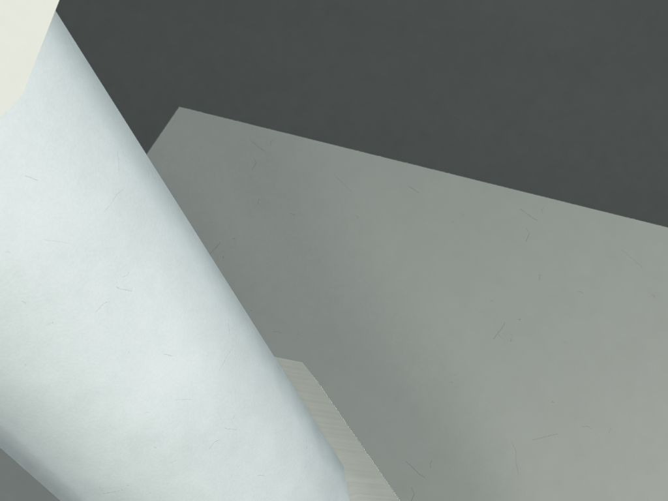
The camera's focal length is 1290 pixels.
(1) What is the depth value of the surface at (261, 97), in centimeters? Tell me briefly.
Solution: About 178 centimeters from the camera.
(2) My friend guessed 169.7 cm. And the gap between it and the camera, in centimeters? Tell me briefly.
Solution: About 178 centimeters from the camera.
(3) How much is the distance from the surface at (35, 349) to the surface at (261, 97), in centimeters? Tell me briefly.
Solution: It comes to 149 centimeters.
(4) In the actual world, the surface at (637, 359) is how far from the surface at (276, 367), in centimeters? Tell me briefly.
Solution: ~35.9 centimeters
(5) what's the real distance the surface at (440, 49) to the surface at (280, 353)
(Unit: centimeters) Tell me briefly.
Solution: About 110.8 centimeters.
